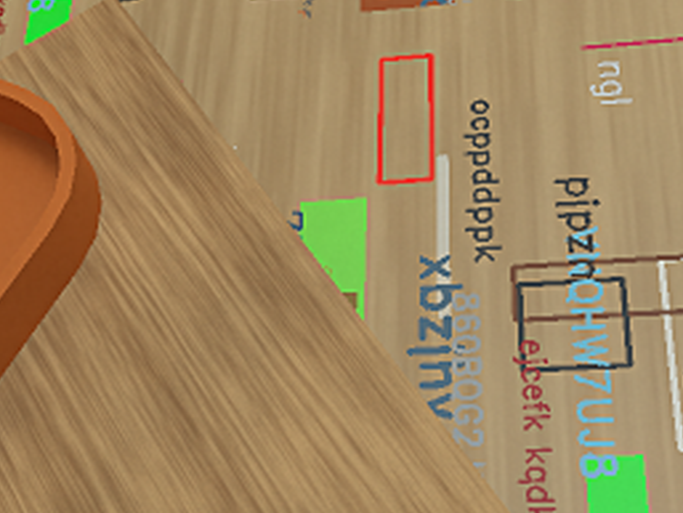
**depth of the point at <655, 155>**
about 37.6 centimetres

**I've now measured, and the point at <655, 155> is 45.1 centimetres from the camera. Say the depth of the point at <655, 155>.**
45.1 centimetres

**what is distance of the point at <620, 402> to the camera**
about 40.1 centimetres

